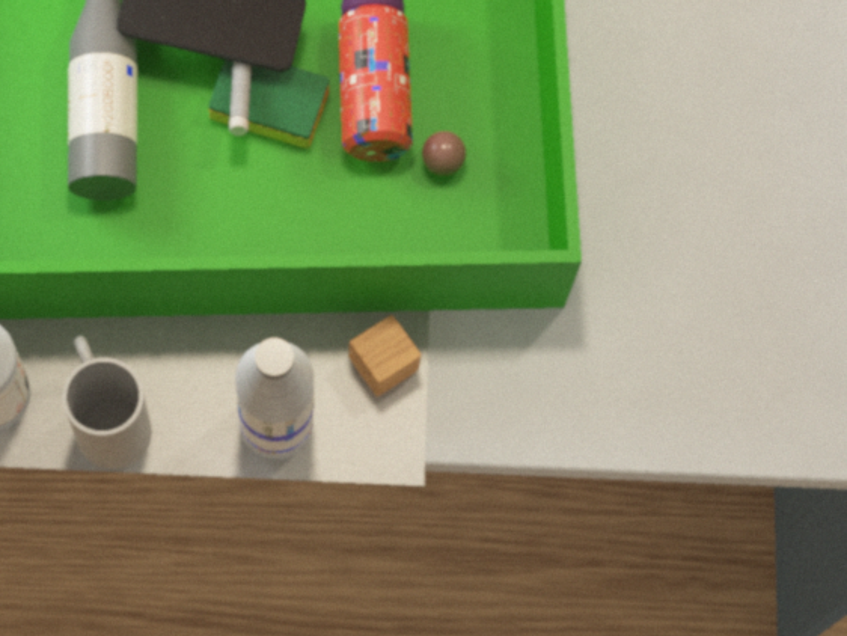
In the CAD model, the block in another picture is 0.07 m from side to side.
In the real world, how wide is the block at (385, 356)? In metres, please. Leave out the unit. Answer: 0.05
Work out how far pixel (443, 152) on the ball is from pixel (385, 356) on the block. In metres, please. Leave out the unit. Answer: 0.2
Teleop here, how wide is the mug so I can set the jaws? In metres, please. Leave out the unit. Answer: 0.07
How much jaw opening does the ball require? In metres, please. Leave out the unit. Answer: 0.04
